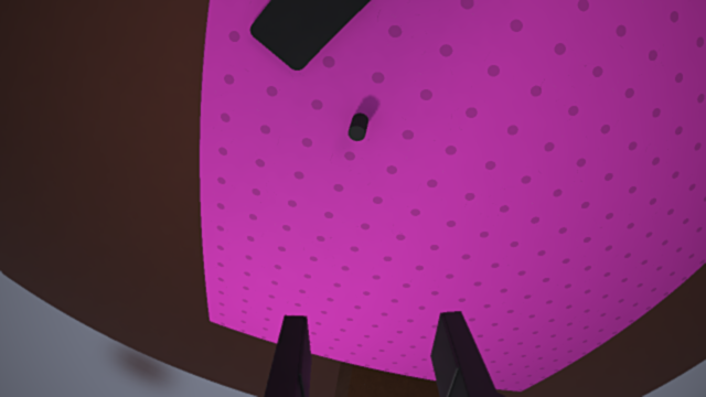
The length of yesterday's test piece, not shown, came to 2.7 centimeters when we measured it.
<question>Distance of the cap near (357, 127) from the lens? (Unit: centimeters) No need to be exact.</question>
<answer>Around 37 centimeters</answer>
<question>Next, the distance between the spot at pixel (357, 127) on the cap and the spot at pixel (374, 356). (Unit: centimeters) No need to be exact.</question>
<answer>Around 62 centimeters</answer>
